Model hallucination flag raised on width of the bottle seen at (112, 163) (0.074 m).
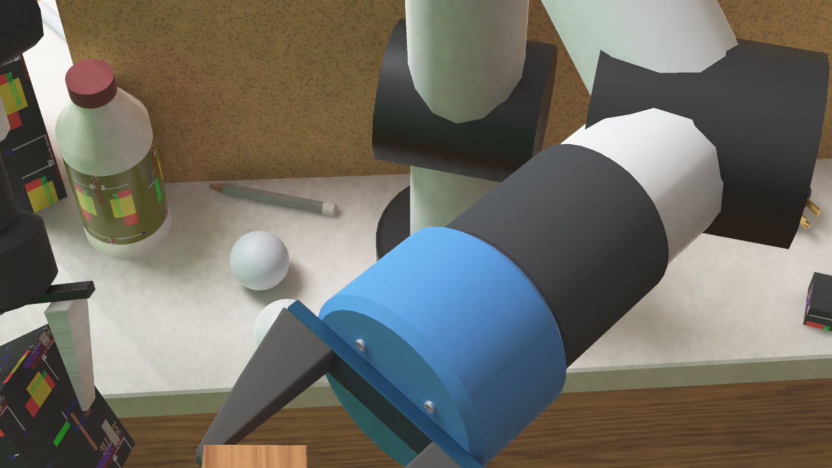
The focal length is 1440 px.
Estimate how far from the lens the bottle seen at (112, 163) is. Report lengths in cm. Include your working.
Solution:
Physical span ≈ 5.9 cm
Opposite edges: (66, 170), (154, 144)
Apparent span = sqrt((154 - 66)^2 + (170 - 144)^2) = 92 px
Distance from the camera = focal length * physical span / apparent span = 1440 * 5.9 / 92 = 92.3 cm
